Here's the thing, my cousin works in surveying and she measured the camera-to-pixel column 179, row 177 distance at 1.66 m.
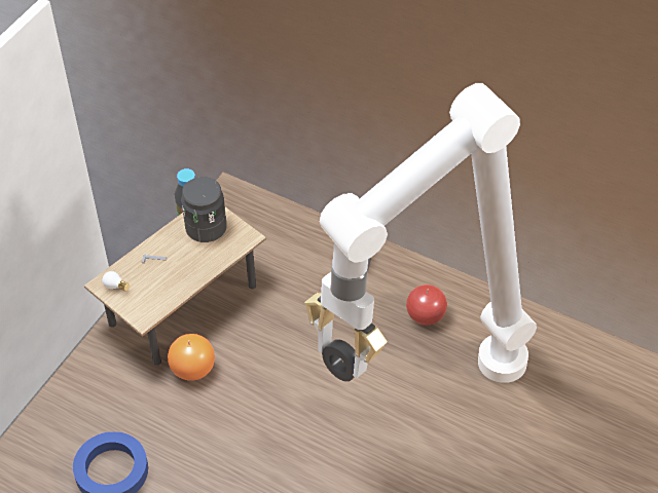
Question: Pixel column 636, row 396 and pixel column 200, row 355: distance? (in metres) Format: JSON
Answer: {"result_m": 0.52}

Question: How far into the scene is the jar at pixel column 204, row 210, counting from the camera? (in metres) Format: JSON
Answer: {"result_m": 1.57}

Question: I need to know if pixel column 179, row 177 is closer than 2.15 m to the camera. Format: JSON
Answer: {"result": true}

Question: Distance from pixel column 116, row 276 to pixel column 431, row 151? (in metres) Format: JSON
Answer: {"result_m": 0.5}

